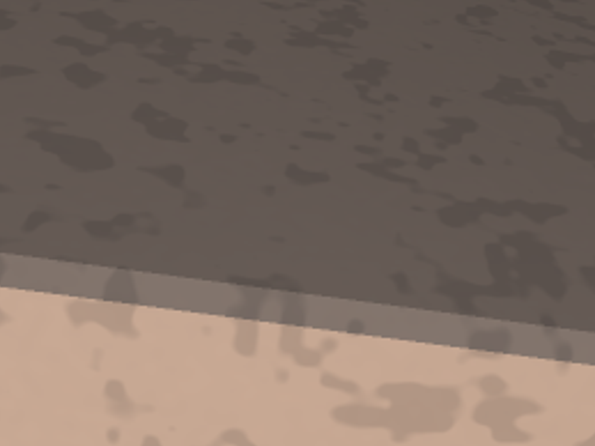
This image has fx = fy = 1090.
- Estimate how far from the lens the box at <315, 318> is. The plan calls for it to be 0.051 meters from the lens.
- 0.037 meters
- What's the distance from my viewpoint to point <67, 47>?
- 0.052 meters
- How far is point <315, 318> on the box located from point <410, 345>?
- 0.003 meters
